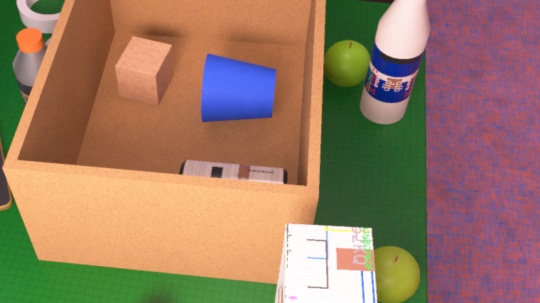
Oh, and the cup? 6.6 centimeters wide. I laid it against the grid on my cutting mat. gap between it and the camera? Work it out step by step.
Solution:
Actual size = 6.6 cm, as given
Endpoints: (202, 87), (273, 93)
Apparent size = √((273 − 202)² + (93 − 87)²) = 71 px
Focal length ≈ 710 px
Depth = focal length × actual size / apparent size = 710 × 6.6 / 71 = 66.0 cm
